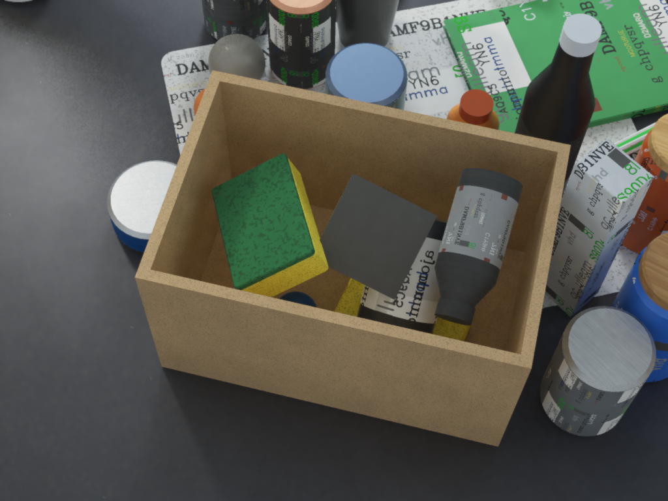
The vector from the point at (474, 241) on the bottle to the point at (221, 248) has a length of 27.5 cm.
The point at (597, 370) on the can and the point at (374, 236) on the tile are 20.3 cm apart.
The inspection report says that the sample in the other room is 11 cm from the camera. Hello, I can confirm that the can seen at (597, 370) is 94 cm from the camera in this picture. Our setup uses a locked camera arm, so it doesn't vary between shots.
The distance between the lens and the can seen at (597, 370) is 94 cm.
